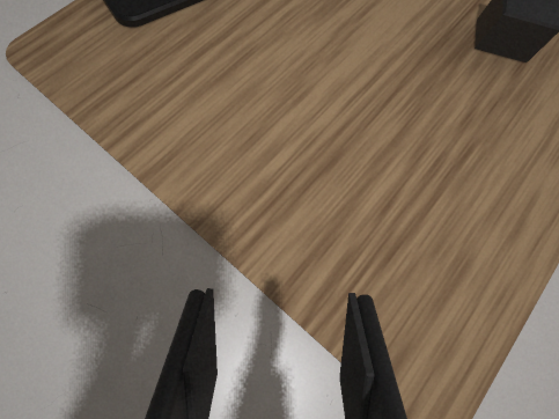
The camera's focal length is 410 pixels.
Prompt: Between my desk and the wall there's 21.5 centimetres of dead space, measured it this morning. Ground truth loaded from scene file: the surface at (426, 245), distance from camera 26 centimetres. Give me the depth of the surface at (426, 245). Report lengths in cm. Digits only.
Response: 26

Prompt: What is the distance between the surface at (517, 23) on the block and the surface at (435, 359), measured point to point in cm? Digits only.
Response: 23.4

